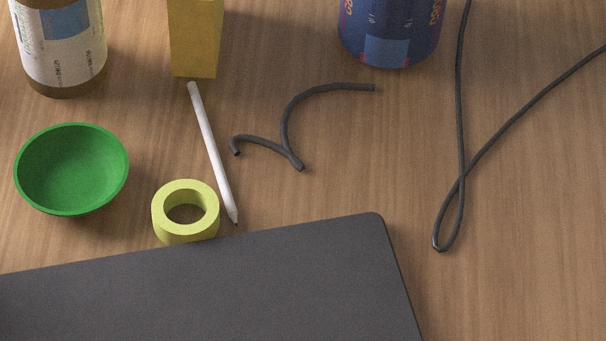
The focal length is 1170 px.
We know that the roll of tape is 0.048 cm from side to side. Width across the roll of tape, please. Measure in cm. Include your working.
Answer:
0.048 cm can't be right, so I'll go by the picture.
Distance ≈ 83.5 cm
Opposite edges: (152, 216), (218, 205)
Size in the image = √((218 − 152)² + (216 − 205)²) = 67 px
Physical size = distance × size in the image ÷ focal length = 83.5 × 67 ÷ 1170 = 4.8 cm
